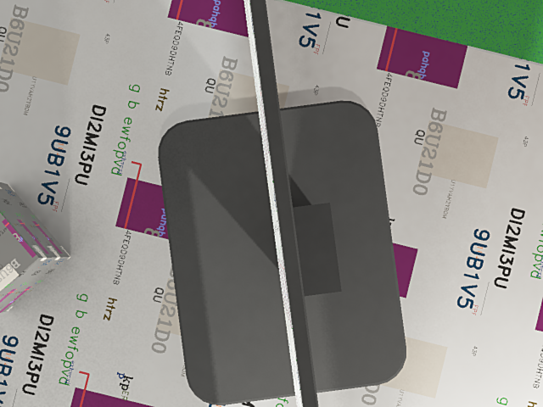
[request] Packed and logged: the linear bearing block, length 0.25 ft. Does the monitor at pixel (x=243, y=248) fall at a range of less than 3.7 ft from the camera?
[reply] No.
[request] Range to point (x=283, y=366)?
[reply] The z-distance from the camera to point (x=283, y=366) is 4.5 ft.
